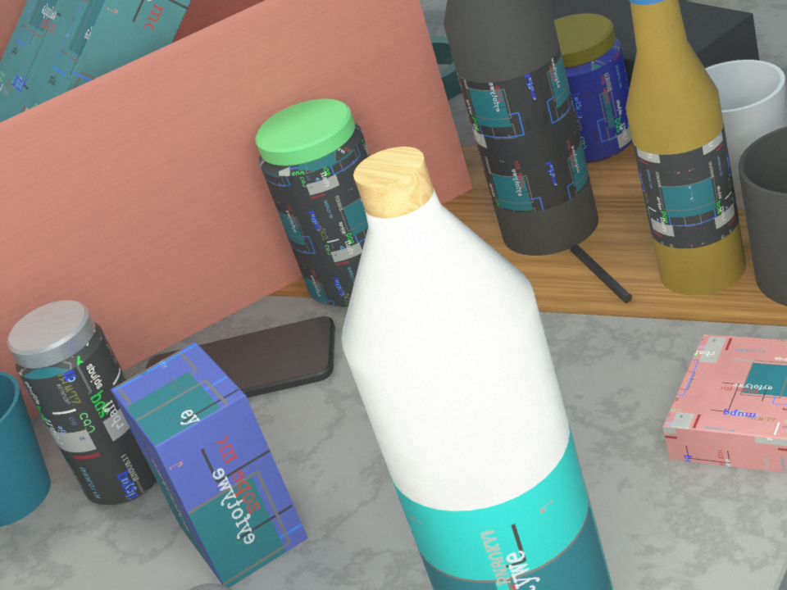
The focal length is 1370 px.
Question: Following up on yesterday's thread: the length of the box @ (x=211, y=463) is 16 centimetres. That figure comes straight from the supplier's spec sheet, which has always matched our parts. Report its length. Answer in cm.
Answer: 16

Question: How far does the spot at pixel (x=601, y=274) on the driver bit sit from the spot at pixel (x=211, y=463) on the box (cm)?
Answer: 38.1

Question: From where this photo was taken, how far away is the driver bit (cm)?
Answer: 112

